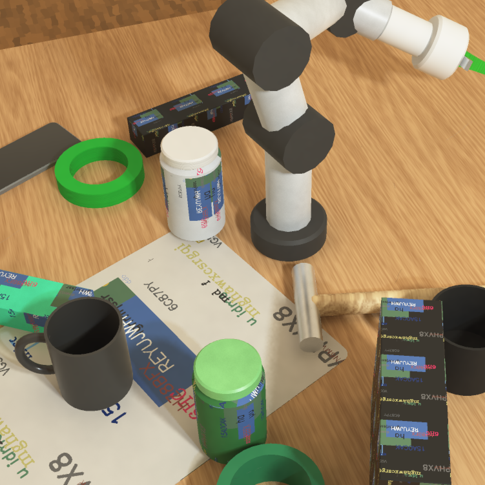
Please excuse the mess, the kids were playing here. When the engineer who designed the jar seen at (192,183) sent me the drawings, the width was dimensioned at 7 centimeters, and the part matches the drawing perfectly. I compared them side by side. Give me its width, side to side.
7 centimeters.
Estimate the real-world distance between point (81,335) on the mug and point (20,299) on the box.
9.4 centimeters.
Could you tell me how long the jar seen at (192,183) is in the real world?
14.1 centimeters.
